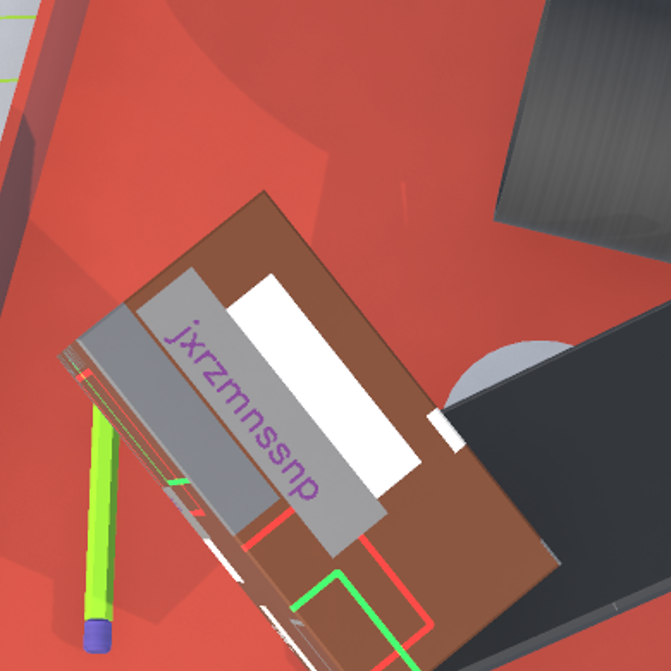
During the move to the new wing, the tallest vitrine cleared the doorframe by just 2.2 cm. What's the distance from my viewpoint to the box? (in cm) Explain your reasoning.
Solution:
Physical size ~ 12.5 cm
Edge pixels: (161, 273), (460, 648)
Size in pixels = sqrt((460 - 161)**2 + (648 - 273)**2) = 480 px
Focal length ~ 2920 px
Distance from the camera = focal length * physical size / size in pixels = 2920 * 12.5 / 480 = 76.0 cm
